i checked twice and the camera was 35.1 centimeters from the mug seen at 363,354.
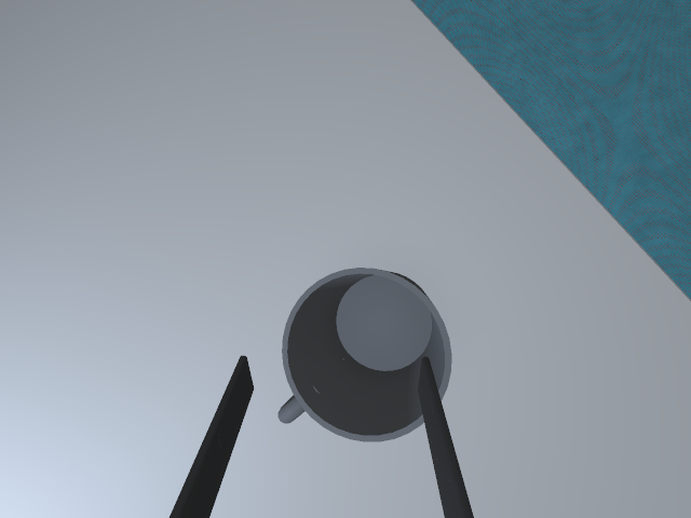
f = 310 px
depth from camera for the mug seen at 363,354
35.1 centimeters
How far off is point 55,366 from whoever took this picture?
45.2 centimeters
